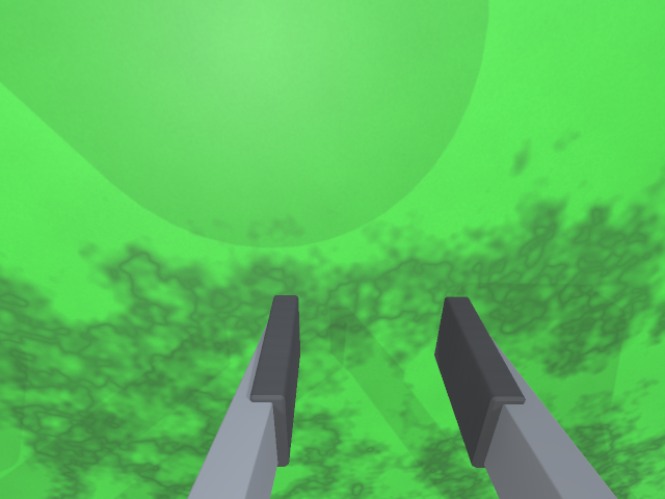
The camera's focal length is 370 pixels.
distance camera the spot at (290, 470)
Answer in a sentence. I'd say 0.156 m.
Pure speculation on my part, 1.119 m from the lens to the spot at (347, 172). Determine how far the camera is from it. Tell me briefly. Depth: 0.095 m.
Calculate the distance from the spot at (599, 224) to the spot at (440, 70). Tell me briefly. Just about 0.066 m.
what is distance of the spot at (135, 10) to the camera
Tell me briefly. Depth: 0.075 m.
